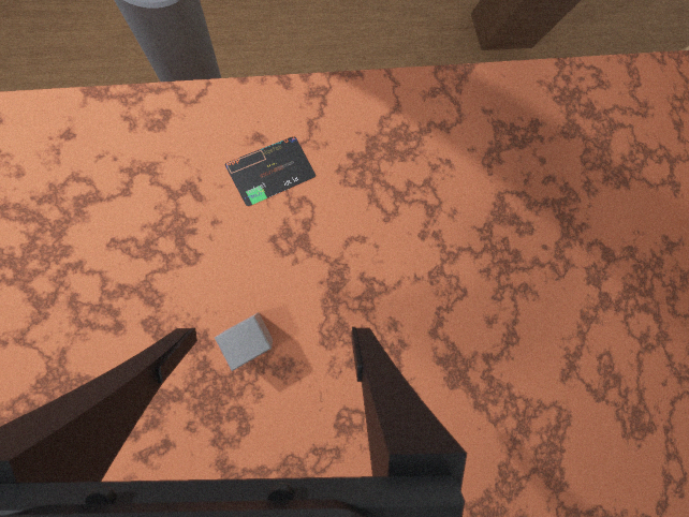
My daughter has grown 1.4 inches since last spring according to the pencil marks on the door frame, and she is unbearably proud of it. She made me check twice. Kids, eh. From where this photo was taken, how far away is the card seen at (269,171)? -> about 12.3 inches
